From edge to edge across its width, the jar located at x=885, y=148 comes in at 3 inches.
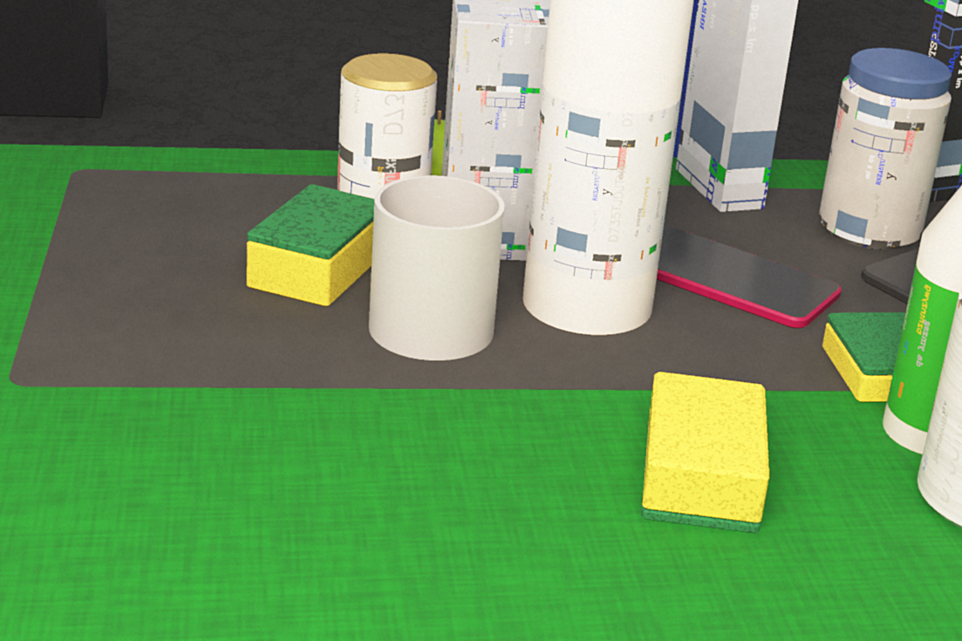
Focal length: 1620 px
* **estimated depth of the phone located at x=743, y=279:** 44 inches
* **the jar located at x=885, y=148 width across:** 3 inches
